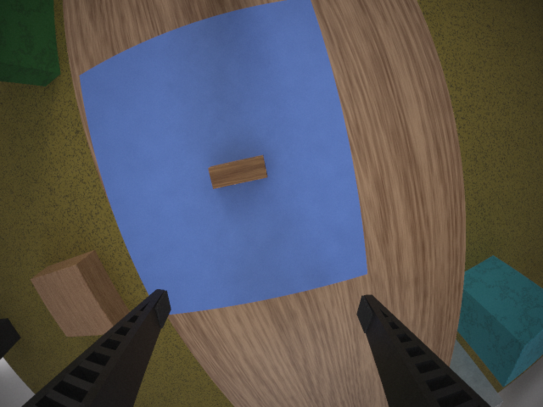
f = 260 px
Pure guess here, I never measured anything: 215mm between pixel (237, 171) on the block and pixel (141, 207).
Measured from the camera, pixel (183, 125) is 387mm away.
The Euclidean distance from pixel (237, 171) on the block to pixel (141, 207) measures 194mm.
